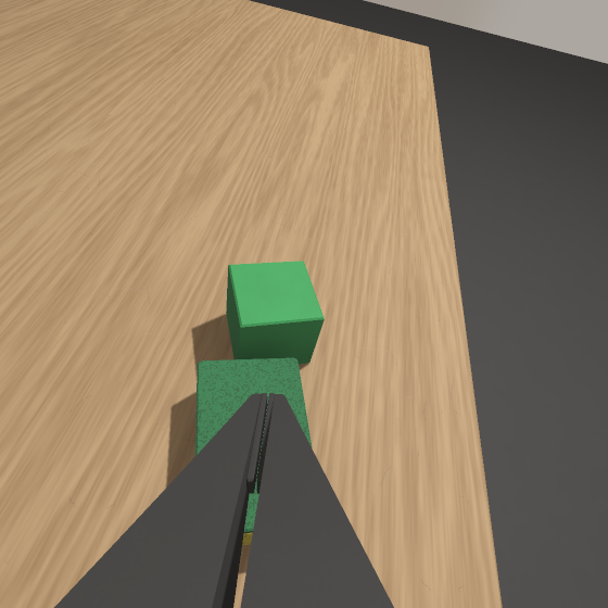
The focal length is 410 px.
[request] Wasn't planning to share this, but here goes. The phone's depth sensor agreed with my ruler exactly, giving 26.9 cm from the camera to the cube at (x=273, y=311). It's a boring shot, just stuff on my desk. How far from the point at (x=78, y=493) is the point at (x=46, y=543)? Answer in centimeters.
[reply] 2.6 cm
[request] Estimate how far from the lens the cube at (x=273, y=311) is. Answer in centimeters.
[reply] It's 26.9 cm.
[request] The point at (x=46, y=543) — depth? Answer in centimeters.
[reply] That's 21.3 cm.
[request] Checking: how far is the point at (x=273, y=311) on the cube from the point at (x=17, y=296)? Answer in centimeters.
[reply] It comes to 20.1 cm.
